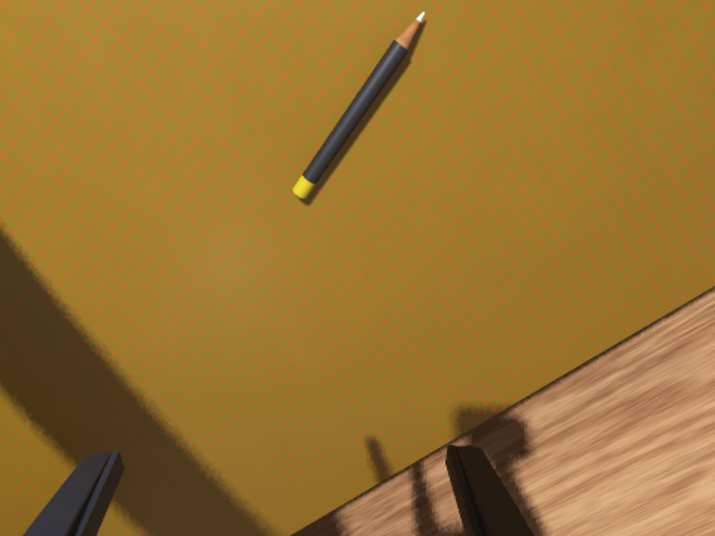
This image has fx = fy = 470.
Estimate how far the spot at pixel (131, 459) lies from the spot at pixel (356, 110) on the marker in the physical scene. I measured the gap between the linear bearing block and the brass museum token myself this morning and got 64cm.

37.6cm

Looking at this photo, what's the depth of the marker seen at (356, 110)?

29cm

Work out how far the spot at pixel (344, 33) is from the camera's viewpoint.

28cm

